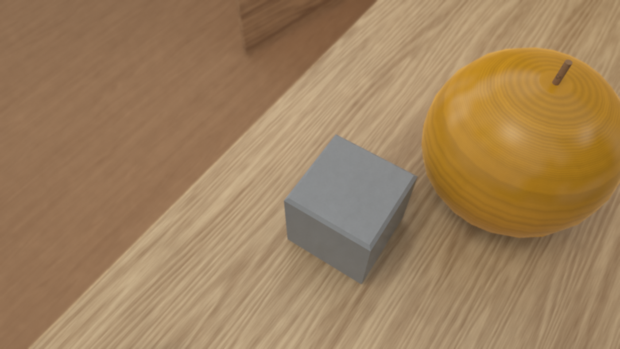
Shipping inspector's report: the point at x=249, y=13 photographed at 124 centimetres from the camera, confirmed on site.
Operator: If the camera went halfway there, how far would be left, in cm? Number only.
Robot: 62
